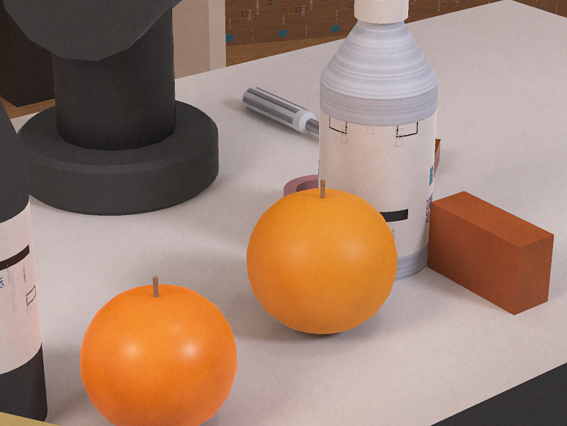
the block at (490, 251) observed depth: 30 inches.
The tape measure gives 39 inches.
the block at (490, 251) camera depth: 39 inches.
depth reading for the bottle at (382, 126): 38 inches.
